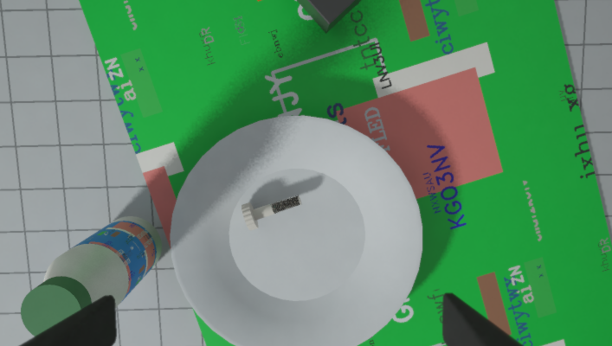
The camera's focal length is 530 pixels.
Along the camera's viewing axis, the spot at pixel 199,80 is 372 millimetres out.
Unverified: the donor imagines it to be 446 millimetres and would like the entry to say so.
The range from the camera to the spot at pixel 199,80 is 372 millimetres.
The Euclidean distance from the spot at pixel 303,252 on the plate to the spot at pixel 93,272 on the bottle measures 149 millimetres.
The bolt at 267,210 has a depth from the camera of 367 millimetres.
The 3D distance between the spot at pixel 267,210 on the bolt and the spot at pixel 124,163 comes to 109 millimetres.
